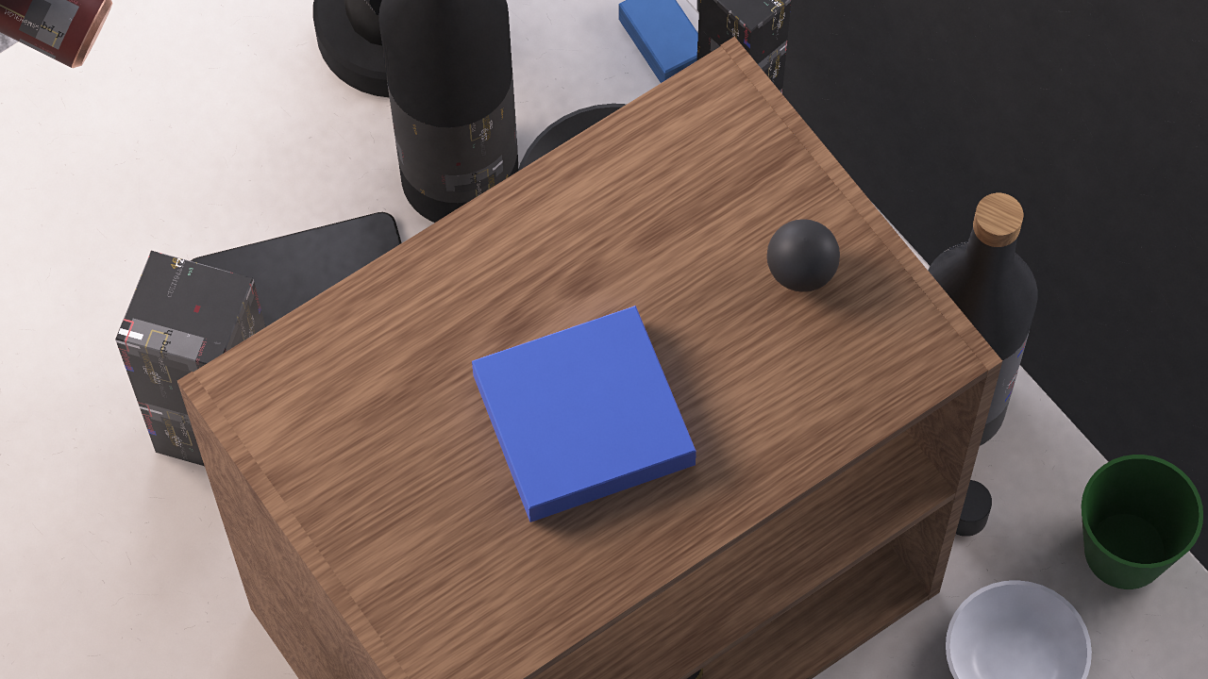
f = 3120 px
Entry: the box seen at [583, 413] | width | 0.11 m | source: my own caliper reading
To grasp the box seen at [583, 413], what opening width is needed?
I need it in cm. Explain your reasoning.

Actual span ~ 11.0 cm, as given
There's nothing to calculate: the width is 11.0 cm.
